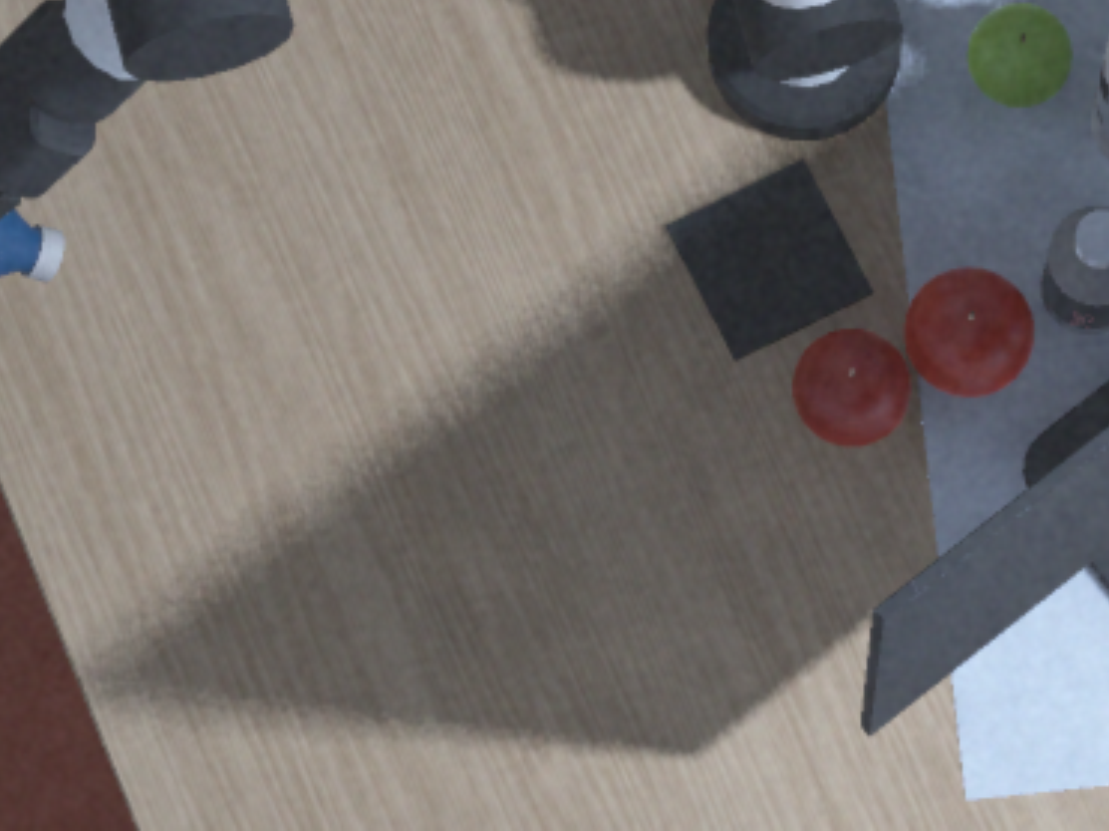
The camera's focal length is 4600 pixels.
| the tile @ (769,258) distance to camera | 8.7 ft |
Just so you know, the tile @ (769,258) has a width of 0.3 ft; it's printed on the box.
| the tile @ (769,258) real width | 0.3 ft |
